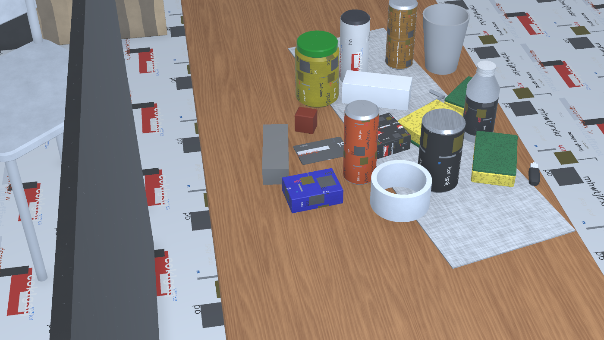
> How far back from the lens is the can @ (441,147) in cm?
Close to 133.1 centimetres.
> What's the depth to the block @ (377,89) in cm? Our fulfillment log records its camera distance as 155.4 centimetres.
The answer is 155.4 centimetres.
